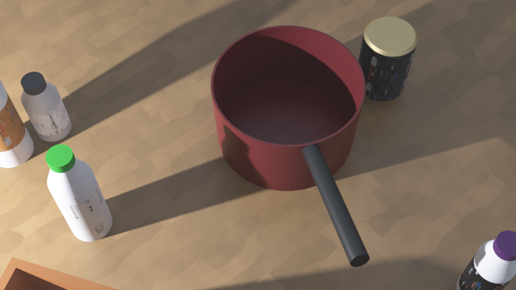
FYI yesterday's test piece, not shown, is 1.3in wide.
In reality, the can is 2.8in wide.
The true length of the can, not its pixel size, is 4.9in.
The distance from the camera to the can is 34.7in.
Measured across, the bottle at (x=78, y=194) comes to 2in.
